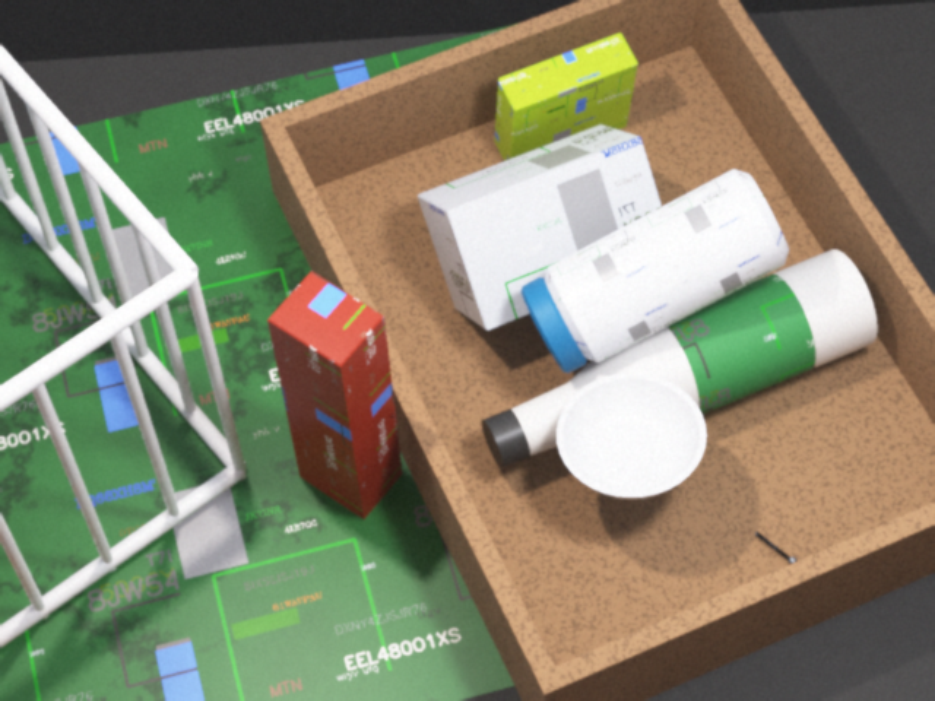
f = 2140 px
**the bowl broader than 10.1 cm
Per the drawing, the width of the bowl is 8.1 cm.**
no

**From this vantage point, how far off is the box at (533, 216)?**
122.6 cm from the camera.

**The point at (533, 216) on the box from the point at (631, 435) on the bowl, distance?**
It comes to 13.9 cm.

